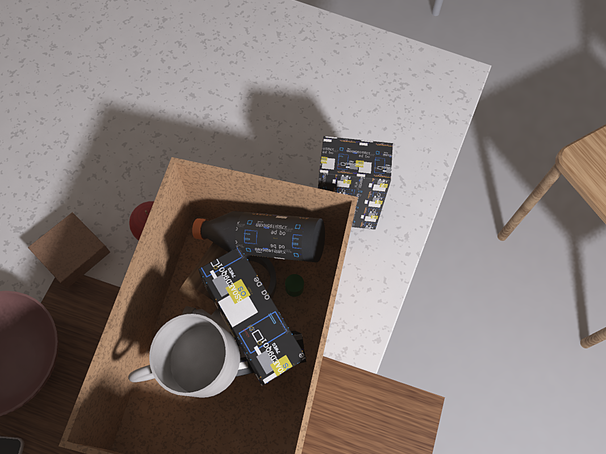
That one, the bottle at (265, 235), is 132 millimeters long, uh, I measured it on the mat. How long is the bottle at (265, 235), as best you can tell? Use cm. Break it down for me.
Actual span = 13.2 cm (from the question)
No estimate is needed, so the answer is 13.2 cm.
